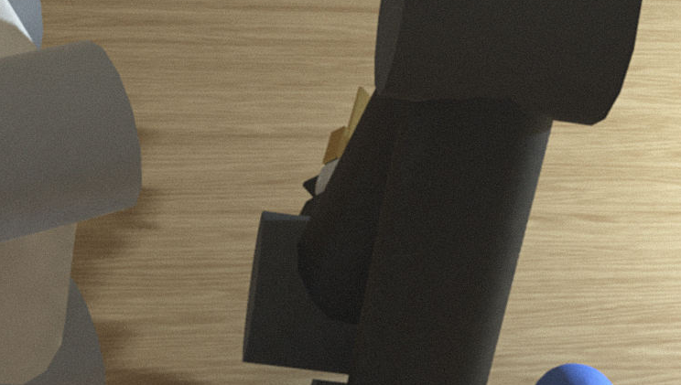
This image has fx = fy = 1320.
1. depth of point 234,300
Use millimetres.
1047
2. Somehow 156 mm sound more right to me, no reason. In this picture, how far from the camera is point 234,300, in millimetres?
1047
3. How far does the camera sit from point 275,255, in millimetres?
880
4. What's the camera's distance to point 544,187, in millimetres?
1202
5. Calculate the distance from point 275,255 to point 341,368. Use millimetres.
93
